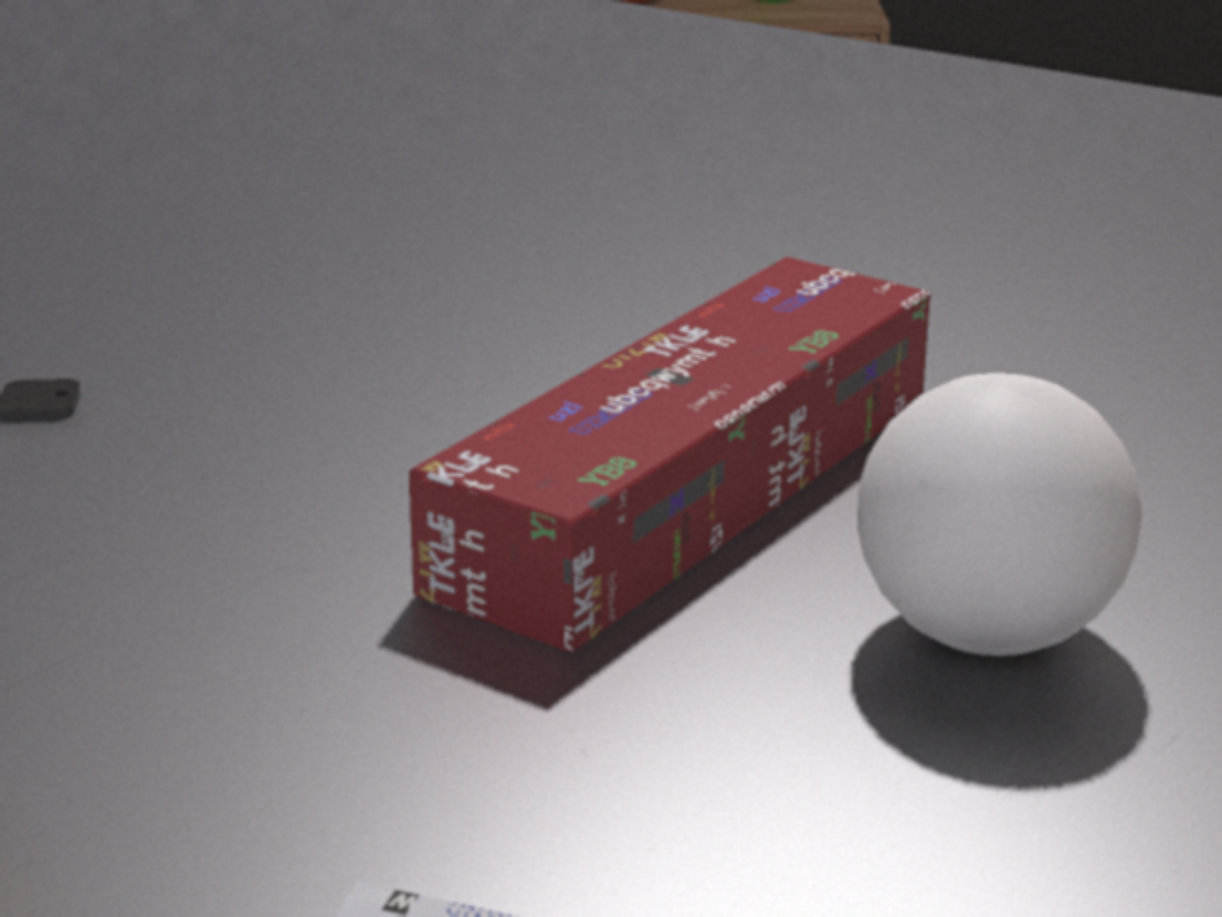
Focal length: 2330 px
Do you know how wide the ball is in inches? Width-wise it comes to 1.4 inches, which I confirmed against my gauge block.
1.4

